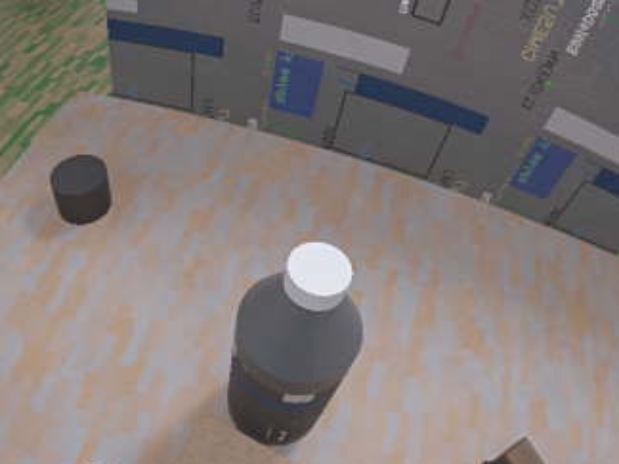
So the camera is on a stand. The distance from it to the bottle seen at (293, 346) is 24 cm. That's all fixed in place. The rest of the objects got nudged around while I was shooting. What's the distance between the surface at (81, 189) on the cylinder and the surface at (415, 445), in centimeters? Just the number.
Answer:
34.6
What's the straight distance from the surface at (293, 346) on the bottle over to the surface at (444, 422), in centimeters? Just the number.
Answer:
19.6
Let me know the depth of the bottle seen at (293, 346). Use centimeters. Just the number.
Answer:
24
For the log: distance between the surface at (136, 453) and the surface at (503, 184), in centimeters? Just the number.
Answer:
54.8
